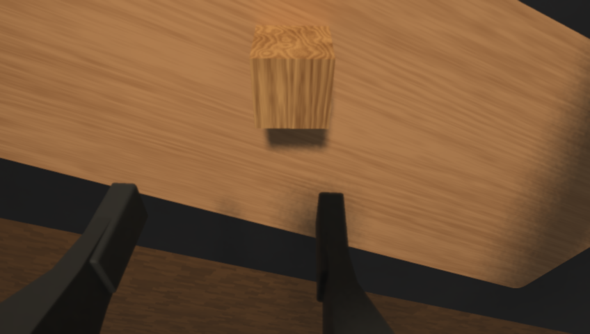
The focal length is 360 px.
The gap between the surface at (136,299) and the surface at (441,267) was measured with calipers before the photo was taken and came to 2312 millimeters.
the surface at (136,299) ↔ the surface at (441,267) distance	2312 millimeters
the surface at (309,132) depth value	278 millimeters
